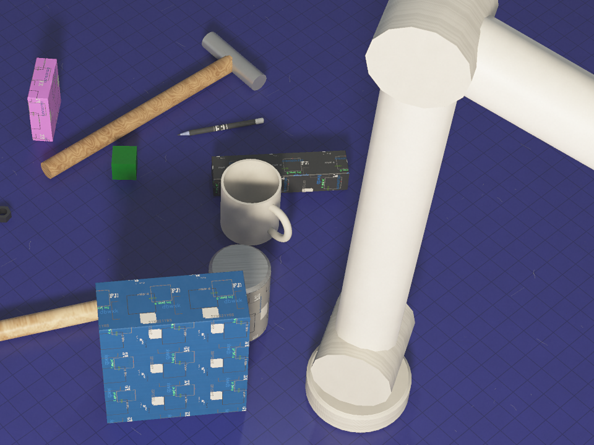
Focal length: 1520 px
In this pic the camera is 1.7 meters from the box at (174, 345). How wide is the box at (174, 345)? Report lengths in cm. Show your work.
Depth = 170.0 cm (your figure)
Opposite edges: (100, 353), (248, 340)
Apparent size = √((248 - 100)² + (353 - 340)²) = 149 px
Real size = depth × apparent size / focal length = 170.0 × 149 / 1520 = 16.7 cm
